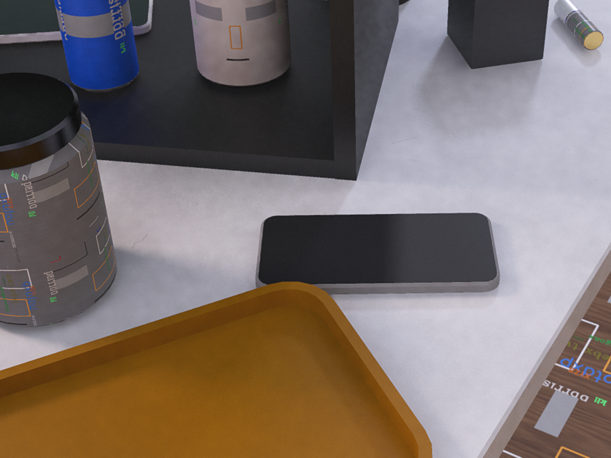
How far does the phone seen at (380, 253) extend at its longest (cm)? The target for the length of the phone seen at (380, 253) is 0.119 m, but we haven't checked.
15 centimeters or so.
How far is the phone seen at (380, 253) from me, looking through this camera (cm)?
About 67 centimeters from the camera.
